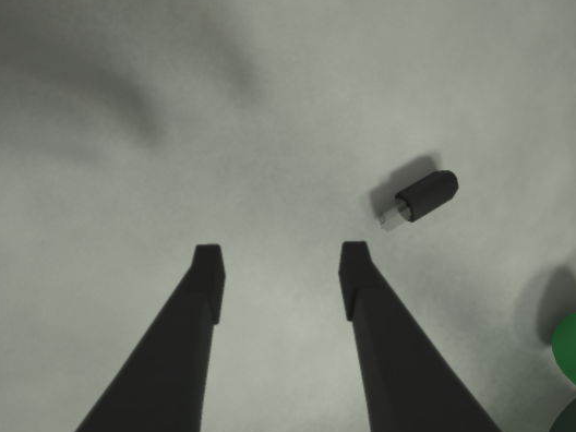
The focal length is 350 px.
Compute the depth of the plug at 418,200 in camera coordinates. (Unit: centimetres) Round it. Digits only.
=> 18
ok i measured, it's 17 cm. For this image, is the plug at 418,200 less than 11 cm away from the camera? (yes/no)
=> No.
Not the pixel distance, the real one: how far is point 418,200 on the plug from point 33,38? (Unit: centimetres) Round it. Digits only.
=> 16
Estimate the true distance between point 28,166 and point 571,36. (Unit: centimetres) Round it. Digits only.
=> 27
